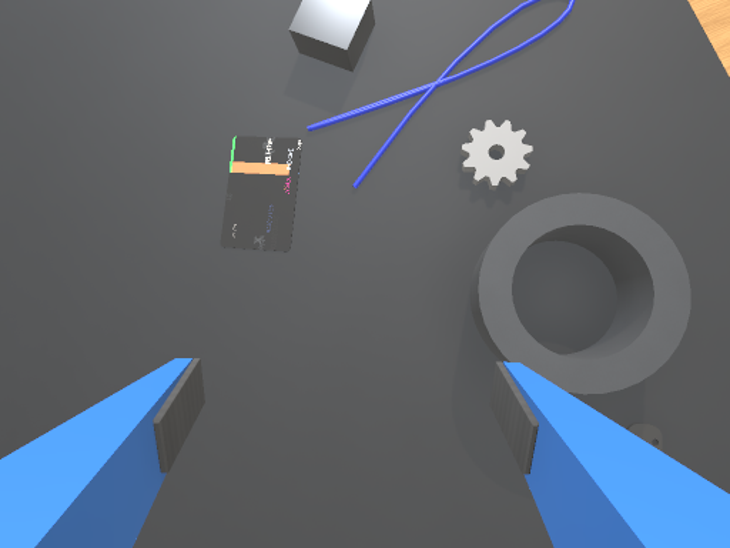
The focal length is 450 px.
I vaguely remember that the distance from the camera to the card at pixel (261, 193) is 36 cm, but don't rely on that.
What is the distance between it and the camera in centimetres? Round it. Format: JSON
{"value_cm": 34}

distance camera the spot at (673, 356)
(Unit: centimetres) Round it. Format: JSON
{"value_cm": 29}

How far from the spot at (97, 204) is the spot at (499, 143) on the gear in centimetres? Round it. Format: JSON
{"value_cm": 31}

